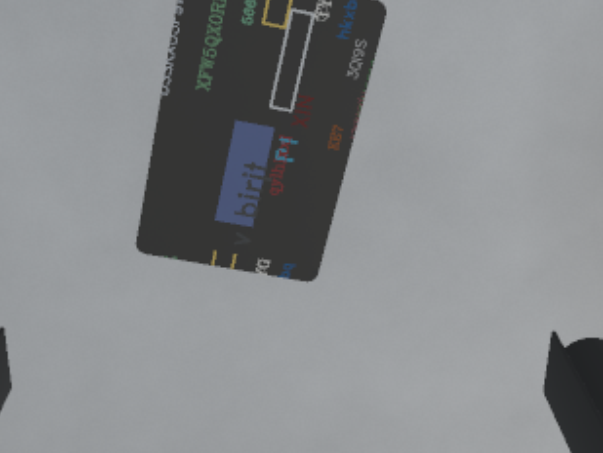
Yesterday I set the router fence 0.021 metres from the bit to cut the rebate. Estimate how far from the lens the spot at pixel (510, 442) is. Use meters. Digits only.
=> 0.282
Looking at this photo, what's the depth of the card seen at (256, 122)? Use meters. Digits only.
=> 0.225
